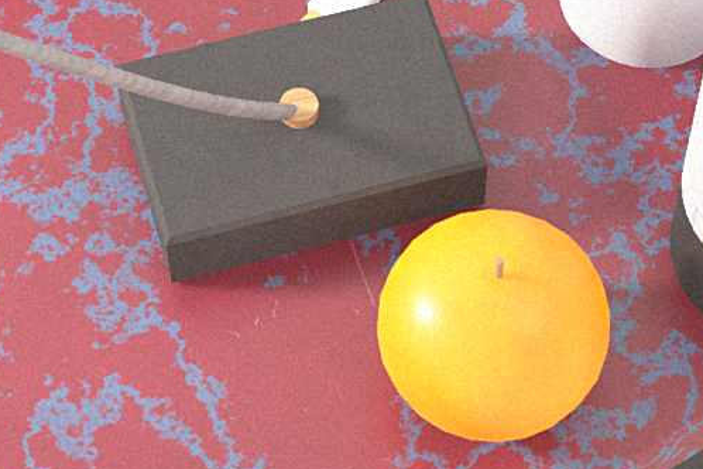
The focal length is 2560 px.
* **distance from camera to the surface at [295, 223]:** 85.9 centimeters.
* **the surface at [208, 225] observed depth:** 84.9 centimeters.
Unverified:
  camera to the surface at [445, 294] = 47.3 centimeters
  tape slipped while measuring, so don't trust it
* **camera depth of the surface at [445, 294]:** 79.6 centimeters.
